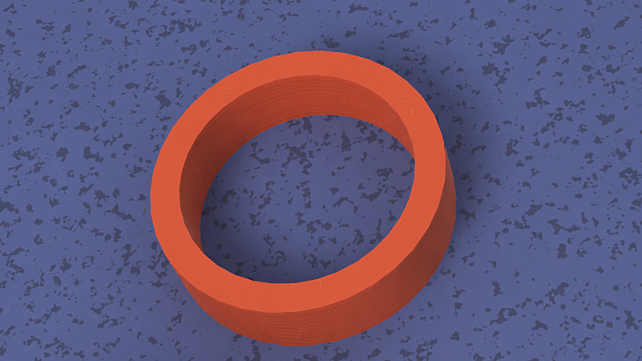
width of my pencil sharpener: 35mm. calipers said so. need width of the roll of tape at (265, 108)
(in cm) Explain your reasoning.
Depth ≈ 48.2 cm
Opposite edges: (172, 265), (440, 131)
Span in the image = √((440 − 172)² + (265 − 131)²) = 300 px
Focal length ≈ 1550 px
True span = depth × span in the image ÷ focal length = 48.2 × 300 ÷ 1550 = 9.3 cm
